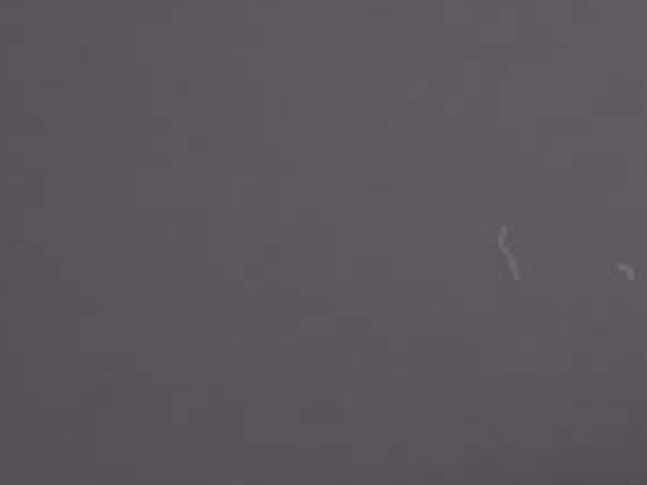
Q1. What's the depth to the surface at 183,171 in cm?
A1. 17.3 centimetres

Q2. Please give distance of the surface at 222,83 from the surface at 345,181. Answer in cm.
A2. 2.8 centimetres

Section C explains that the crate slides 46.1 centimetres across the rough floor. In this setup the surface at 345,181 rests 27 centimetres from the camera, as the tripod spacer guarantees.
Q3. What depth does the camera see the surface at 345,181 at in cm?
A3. 27 centimetres

